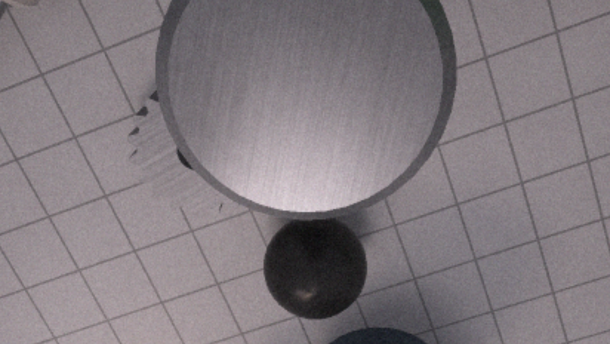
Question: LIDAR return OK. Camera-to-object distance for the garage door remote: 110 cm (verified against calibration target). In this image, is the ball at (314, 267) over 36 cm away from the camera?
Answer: nope

